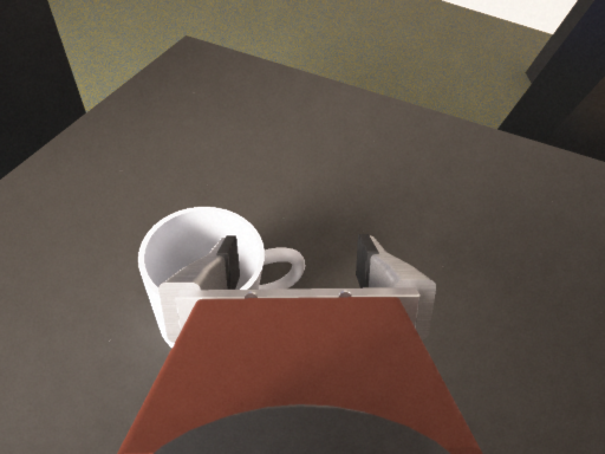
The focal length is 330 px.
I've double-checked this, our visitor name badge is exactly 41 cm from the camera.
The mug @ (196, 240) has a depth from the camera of 25 cm.
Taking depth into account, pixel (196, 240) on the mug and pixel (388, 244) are 20 cm apart.
